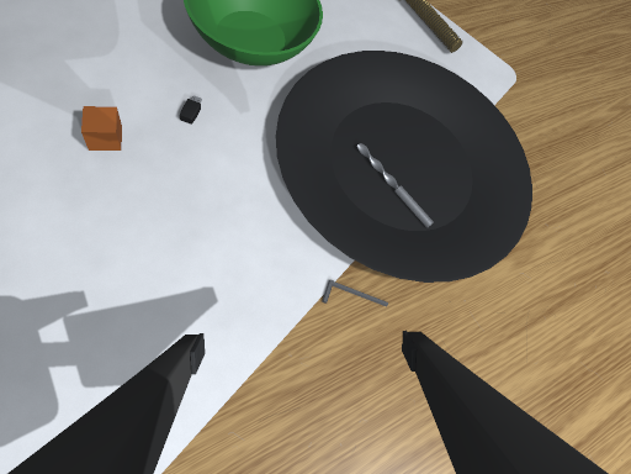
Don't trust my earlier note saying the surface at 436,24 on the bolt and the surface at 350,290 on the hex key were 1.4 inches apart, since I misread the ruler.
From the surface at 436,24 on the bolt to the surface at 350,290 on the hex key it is 12 inches.
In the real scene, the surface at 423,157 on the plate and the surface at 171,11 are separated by 10.5 inches, point to point.
